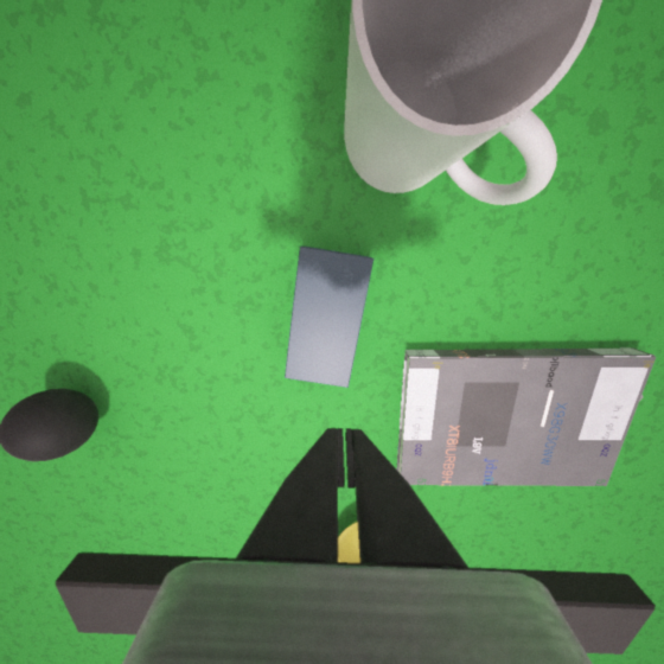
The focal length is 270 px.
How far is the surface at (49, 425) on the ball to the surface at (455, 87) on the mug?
14.3 inches.
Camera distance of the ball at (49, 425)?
7.9 inches.
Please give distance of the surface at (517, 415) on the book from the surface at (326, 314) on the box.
7.2 inches.
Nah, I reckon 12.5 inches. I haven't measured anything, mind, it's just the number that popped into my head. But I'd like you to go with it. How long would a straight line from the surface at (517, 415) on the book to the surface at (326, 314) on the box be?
7.2 inches.
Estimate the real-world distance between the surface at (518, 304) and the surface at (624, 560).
13.3 inches.
